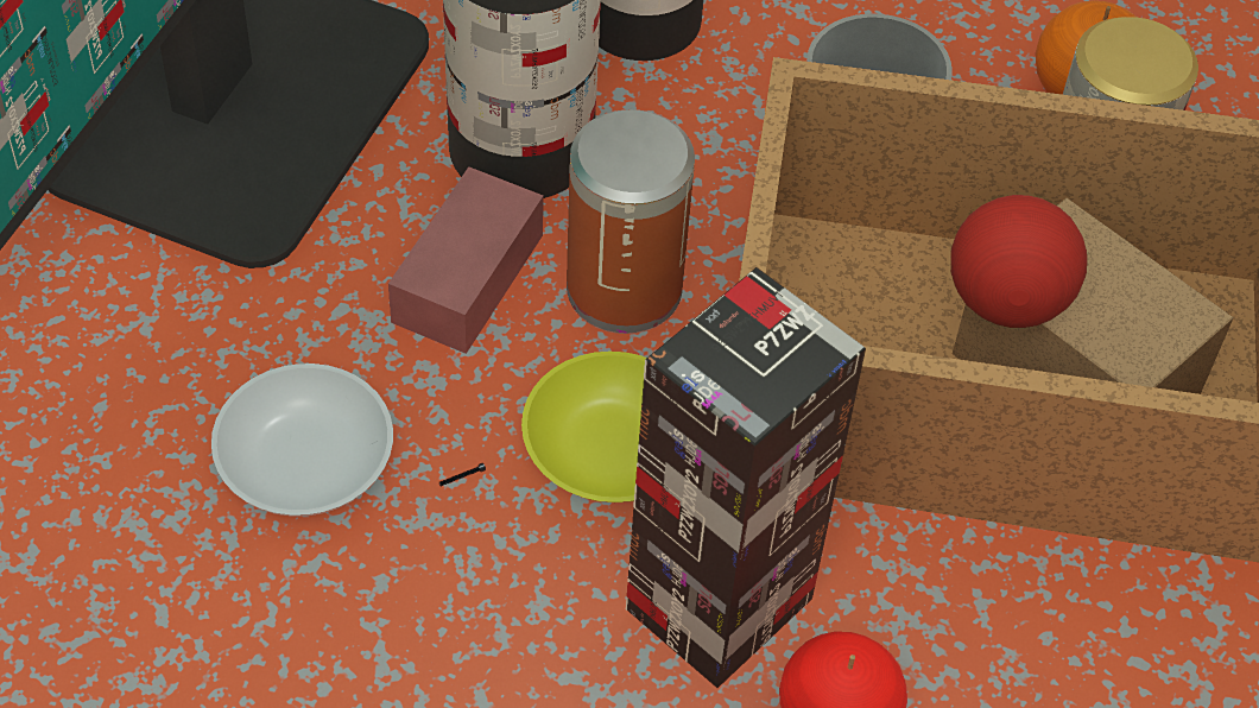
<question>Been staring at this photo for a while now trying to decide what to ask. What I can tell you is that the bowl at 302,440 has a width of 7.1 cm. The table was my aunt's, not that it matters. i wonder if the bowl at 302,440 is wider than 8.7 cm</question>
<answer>No.</answer>
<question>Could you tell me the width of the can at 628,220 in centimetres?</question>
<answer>4.7</answer>
